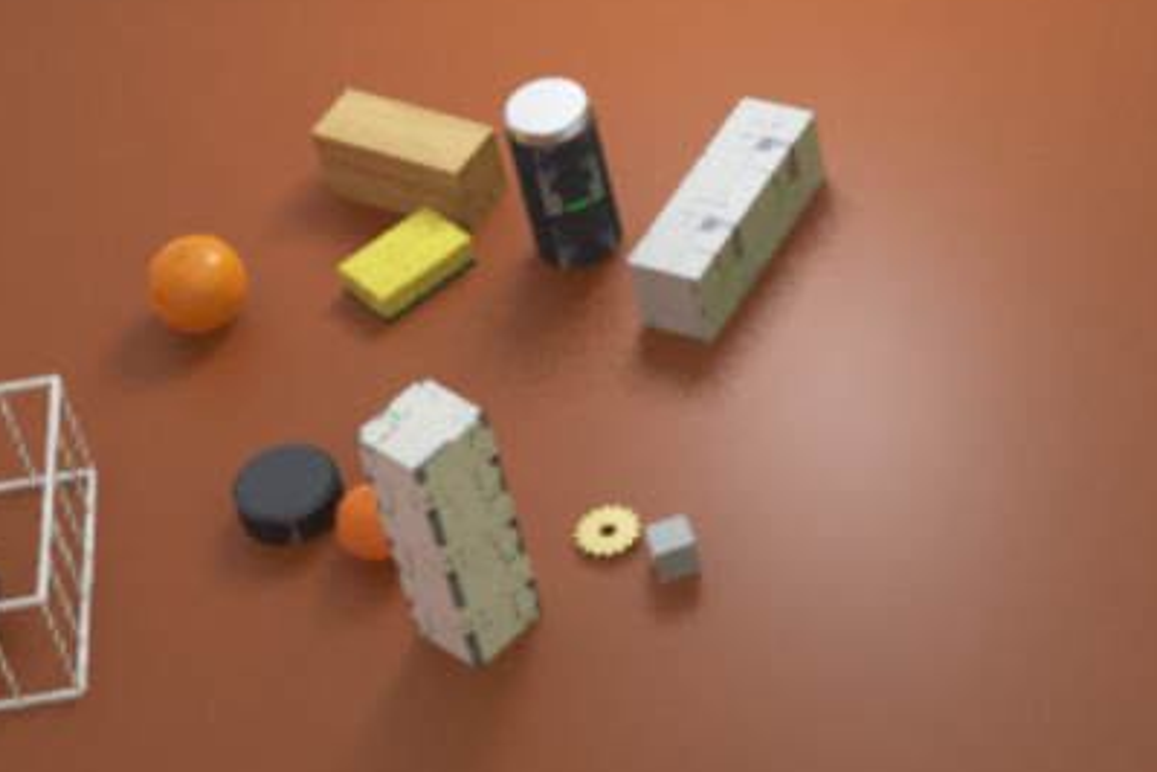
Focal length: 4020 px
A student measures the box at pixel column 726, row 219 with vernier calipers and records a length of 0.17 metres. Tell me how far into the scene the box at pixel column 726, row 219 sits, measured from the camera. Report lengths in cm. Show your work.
Real size = 17.0 cm (from the question)
Opposite edges: (653, 324), (803, 110)
Size in pixels = √((803 - 653)² + (324 - 110)²) = 261 px
Depth = focal length · real size / size in pixels = 4020 · 17.0 / 261 = 261.8 cm
